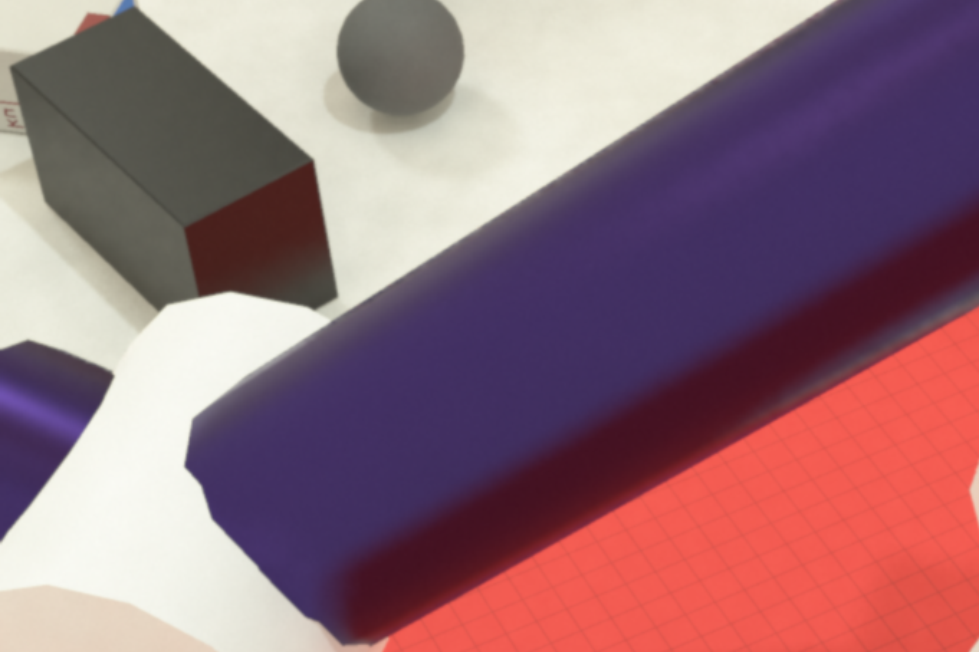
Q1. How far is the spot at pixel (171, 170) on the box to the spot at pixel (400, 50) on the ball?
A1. 10.7 cm

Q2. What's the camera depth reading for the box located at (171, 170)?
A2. 91.1 cm

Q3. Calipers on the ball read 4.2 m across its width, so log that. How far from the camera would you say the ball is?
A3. 98.8 cm

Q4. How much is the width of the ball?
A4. That 4.2 m doesn't fit this picture. I'd estimate 4.2 cm.

